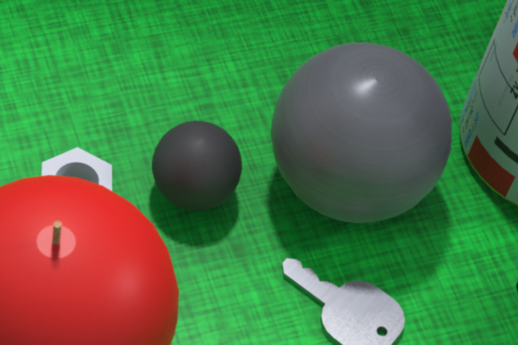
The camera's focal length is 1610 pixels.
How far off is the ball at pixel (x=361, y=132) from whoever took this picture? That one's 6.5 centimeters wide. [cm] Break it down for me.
Physical size = 6.5 cm (your figure)
Edges: (271, 132), (451, 132)
Size in the image = 451 − 271 = 180 px
Distance = focal length × physical size ÷ size in the image = 1610 × 6.5 ÷ 180 = 58.1 cm
